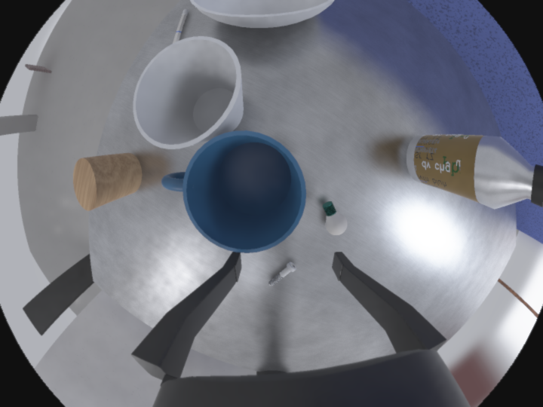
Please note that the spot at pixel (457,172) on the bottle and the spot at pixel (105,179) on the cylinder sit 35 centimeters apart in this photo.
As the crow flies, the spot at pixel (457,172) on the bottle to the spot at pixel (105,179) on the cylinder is 35 centimeters.
